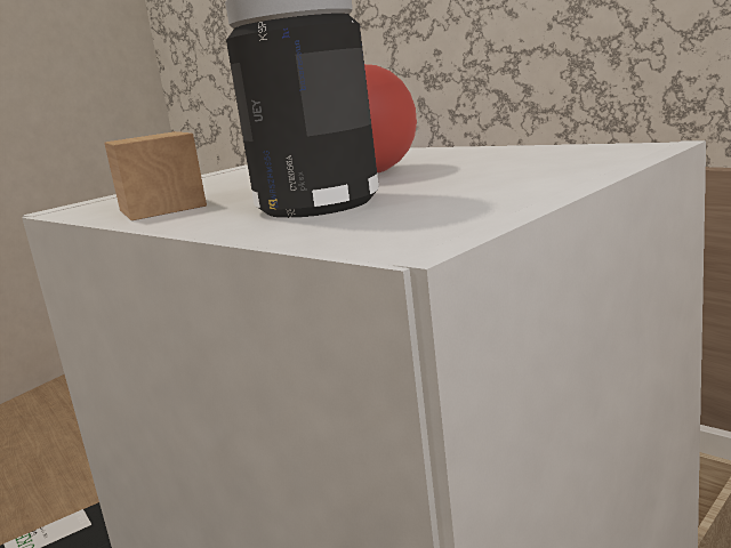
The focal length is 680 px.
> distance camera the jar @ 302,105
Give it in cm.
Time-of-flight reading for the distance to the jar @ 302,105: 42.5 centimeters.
42.5 centimeters
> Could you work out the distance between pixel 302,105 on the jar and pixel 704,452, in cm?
81.4 centimeters
